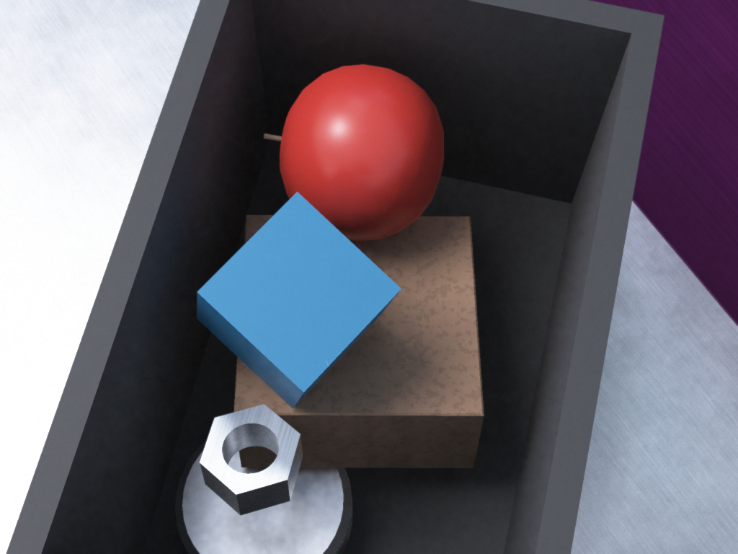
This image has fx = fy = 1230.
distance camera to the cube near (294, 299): 50 centimetres.
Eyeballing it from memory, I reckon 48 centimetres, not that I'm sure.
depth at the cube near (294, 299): 50 centimetres.
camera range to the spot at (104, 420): 49 centimetres.
